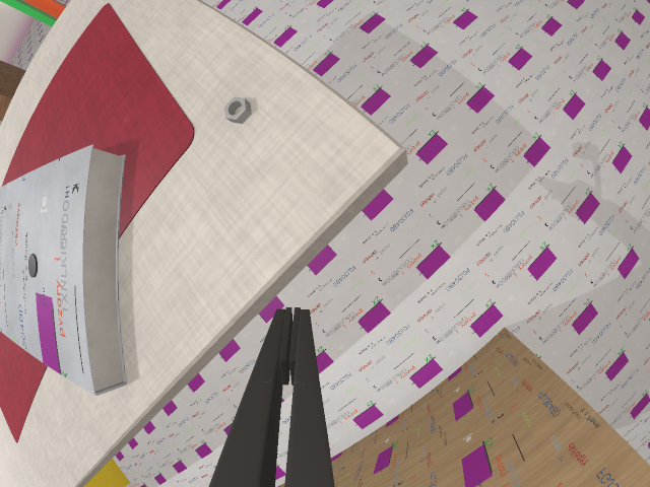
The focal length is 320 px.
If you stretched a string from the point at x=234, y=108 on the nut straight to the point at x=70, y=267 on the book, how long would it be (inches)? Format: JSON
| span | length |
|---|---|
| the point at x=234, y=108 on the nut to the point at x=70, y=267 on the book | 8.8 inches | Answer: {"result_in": 8.8}
